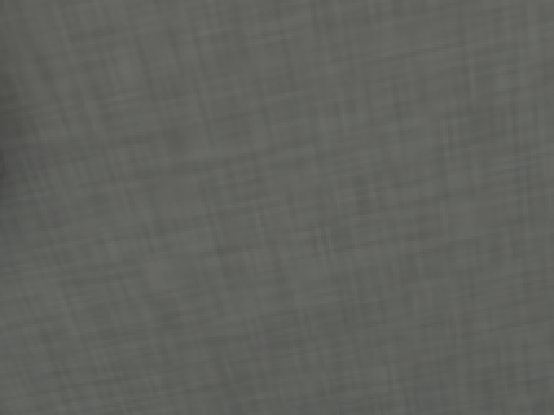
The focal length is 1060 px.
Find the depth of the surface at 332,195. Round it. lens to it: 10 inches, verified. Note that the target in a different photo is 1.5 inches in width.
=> 10 inches
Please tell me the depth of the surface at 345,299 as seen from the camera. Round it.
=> 11 inches
